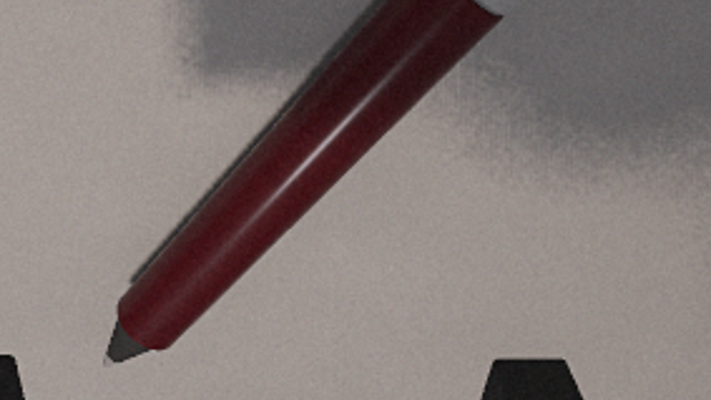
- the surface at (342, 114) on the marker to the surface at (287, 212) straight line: 0.025 metres
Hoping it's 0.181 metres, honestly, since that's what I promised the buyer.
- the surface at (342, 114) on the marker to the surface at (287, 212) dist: 0.025 metres
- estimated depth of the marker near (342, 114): 0.161 metres
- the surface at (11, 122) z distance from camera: 0.173 metres
